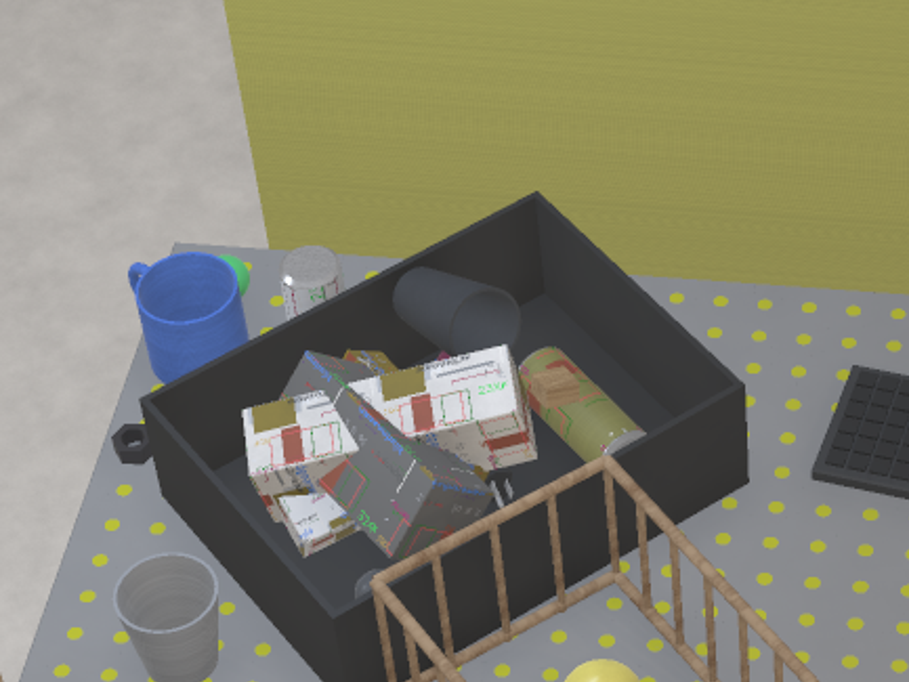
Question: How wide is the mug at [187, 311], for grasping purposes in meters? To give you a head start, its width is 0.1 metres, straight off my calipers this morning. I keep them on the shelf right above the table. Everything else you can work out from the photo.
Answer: The physical width of the mug at [187, 311] comes out to 0.1 metres.

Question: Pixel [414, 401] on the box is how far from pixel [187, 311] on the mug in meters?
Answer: The vector from pixel [187, 311] on the mug to pixel [414, 401] on the box has a length of 0.42 metres.

